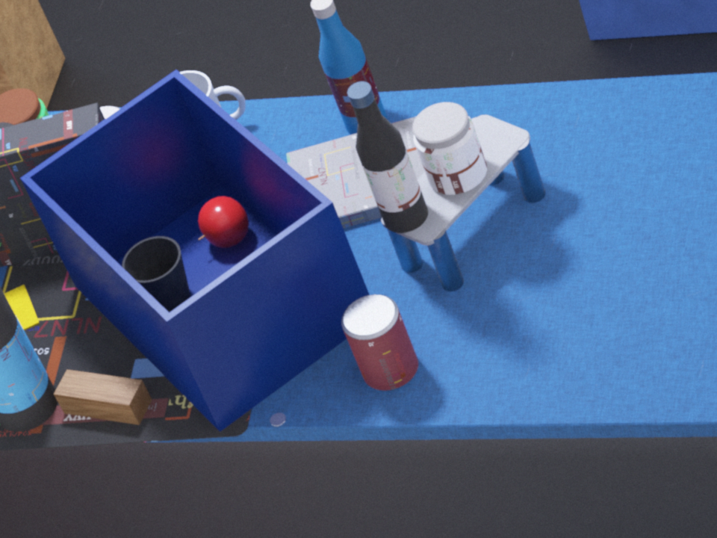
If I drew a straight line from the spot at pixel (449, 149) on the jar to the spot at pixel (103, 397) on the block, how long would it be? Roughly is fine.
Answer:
It's about 2 feet.
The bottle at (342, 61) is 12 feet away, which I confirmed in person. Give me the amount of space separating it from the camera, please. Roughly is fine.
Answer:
12 feet, as you mentioned.
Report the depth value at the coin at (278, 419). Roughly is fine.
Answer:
11 feet.
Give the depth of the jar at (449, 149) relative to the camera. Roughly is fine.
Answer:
The camera is 11 feet from the jar at (449, 149).
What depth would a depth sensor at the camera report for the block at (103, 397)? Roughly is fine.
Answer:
The depth is 12 feet.
